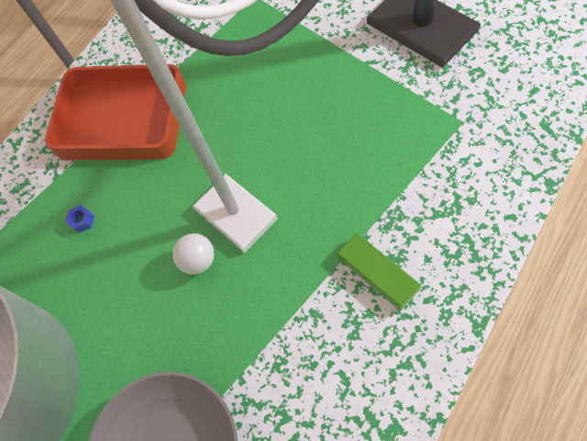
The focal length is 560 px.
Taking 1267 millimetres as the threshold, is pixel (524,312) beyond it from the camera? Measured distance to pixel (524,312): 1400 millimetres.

Yes

